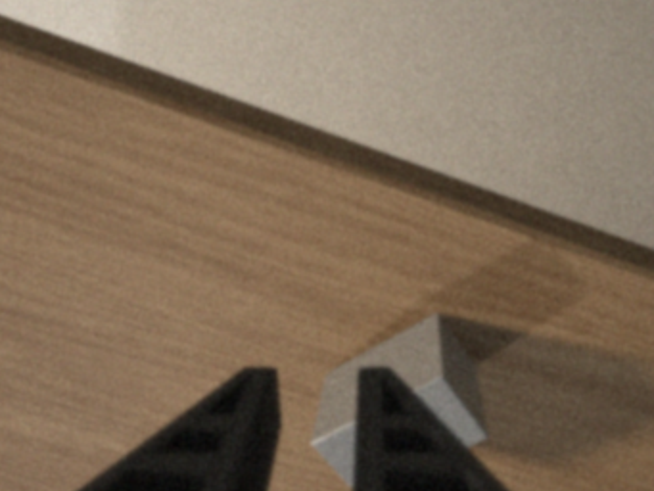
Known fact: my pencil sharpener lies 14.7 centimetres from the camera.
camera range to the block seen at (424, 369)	15.2 centimetres.
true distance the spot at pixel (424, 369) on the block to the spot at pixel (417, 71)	79.1 centimetres.
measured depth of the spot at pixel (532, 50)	84.3 centimetres.
